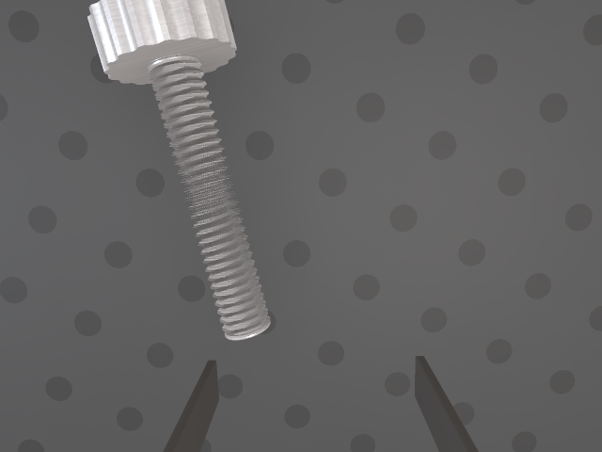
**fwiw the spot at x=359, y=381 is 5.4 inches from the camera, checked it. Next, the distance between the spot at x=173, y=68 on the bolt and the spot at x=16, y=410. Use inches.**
roughly 5 inches

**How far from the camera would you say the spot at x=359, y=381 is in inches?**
5.4 inches

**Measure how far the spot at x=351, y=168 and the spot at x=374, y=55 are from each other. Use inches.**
roughly 1.4 inches

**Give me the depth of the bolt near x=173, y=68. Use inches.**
roughly 3.9 inches

